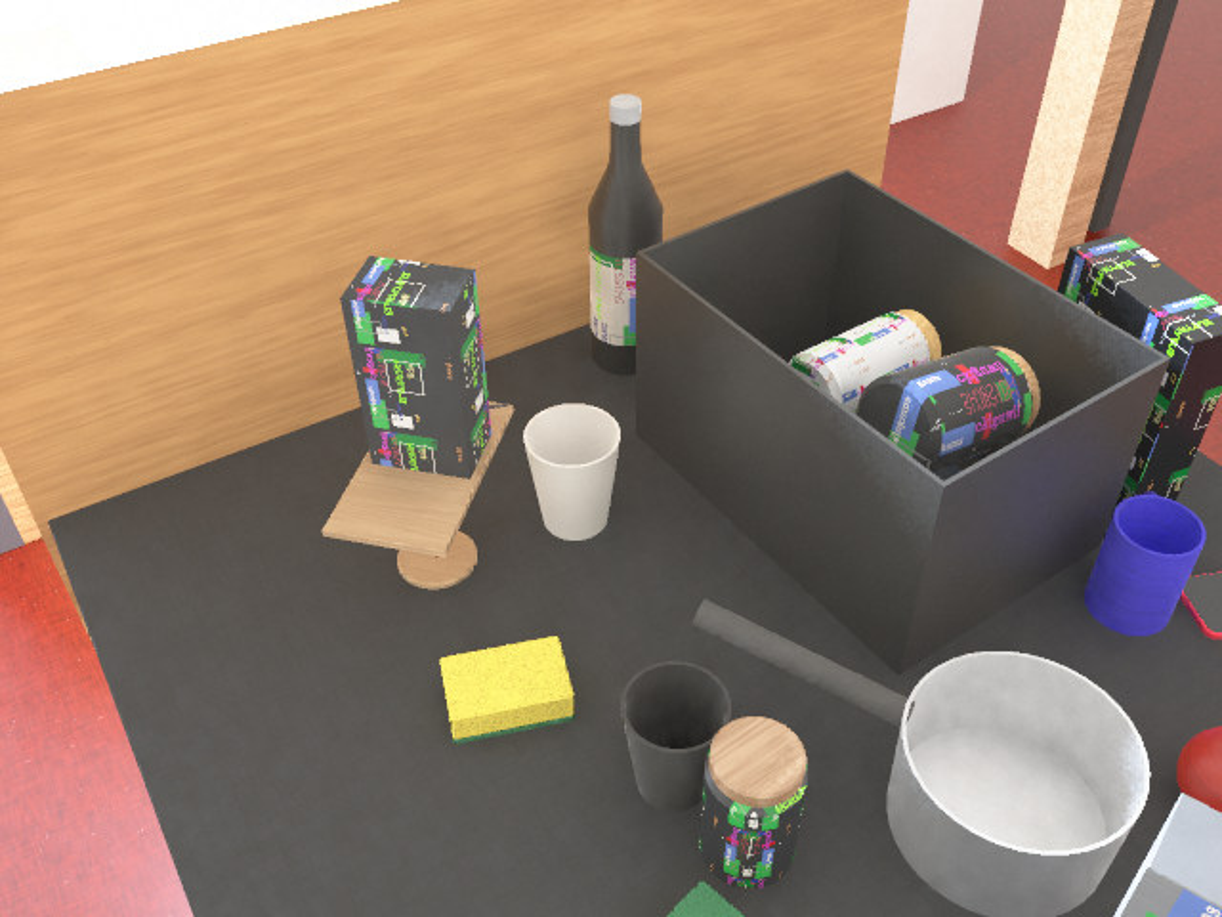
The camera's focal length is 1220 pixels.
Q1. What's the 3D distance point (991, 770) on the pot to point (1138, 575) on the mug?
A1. 21.1 centimeters

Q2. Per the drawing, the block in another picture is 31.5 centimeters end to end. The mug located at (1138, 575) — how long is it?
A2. 12.1 centimeters

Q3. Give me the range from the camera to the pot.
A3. 95.4 centimeters

